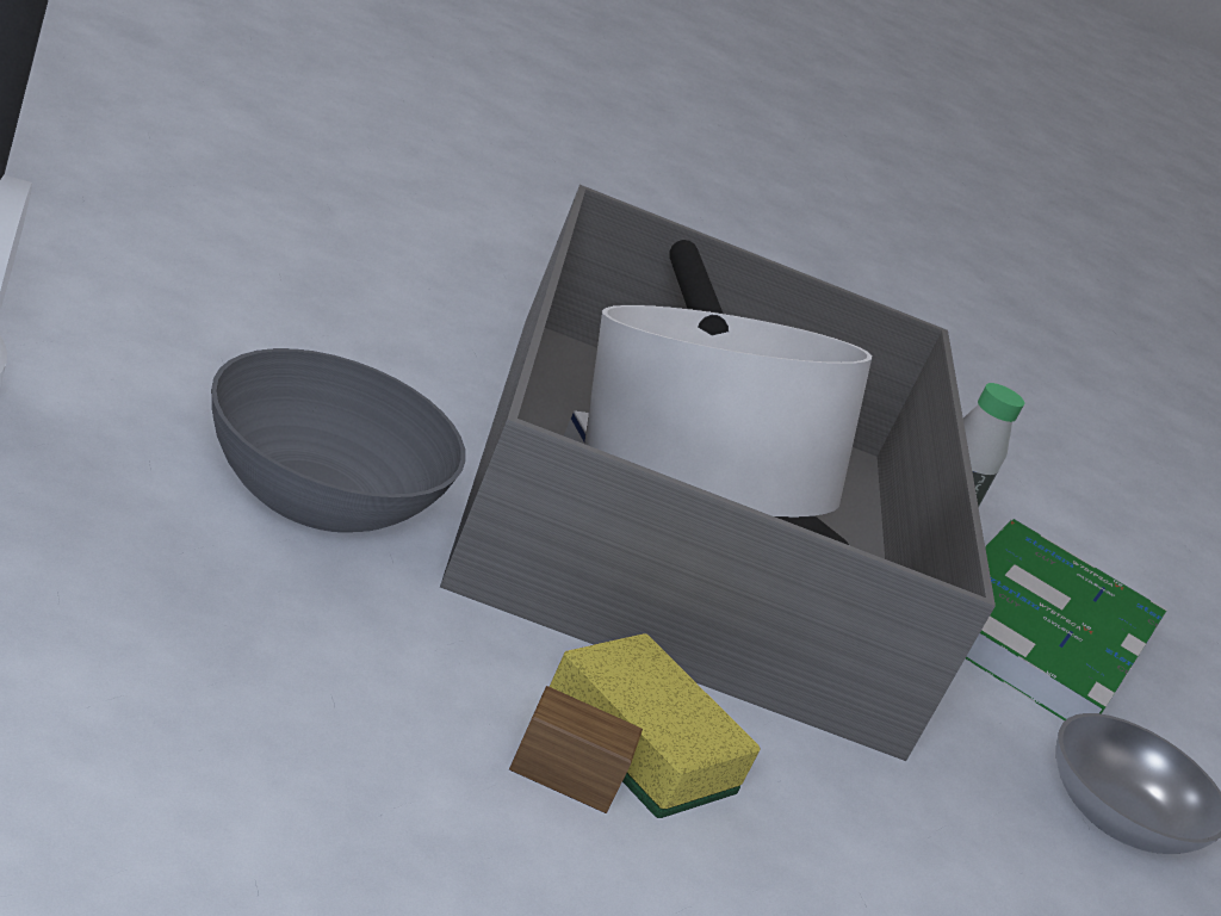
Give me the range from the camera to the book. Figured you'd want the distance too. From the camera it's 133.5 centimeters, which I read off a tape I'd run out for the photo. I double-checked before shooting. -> The depth is 133.5 centimeters.
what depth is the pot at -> 112.1 centimeters.
